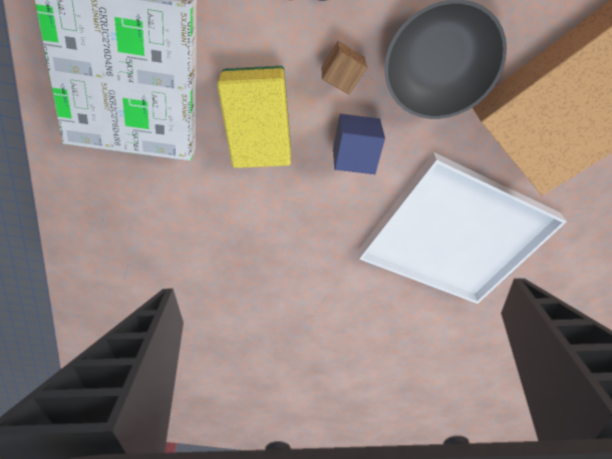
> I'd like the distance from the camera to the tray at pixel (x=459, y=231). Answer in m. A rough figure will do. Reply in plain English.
Measured from the camera, the tray at pixel (x=459, y=231) is 0.53 meters away.
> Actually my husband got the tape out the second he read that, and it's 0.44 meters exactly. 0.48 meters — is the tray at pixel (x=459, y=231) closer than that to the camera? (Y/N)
Y
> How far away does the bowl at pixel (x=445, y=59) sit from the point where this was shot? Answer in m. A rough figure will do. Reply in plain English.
The depth of the bowl at pixel (x=445, y=59) is 0.34 meters.
